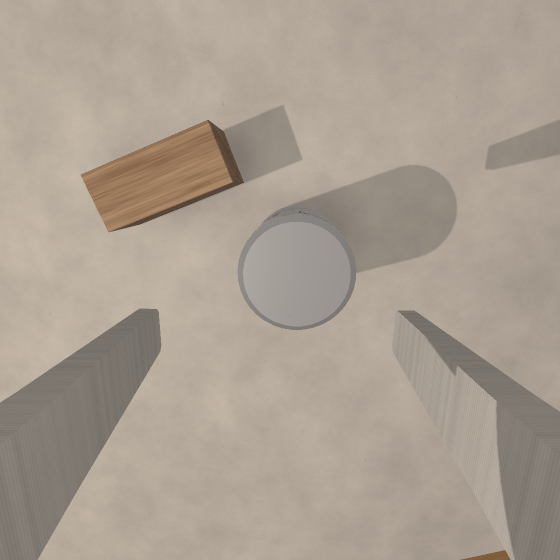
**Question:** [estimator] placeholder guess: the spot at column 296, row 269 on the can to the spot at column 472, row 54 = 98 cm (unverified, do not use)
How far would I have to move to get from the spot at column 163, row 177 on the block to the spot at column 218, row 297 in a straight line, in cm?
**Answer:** 12.5

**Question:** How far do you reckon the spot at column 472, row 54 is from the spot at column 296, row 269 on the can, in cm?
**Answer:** 23

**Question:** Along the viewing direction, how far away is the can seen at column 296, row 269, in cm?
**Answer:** 22.8

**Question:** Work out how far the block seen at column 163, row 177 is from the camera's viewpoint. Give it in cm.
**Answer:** 26.8

